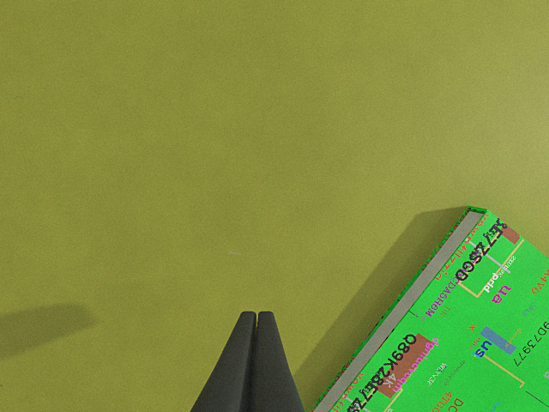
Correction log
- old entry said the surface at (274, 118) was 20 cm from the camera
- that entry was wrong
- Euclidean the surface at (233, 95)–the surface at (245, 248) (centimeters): 8.3
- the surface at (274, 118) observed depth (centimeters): 15.5
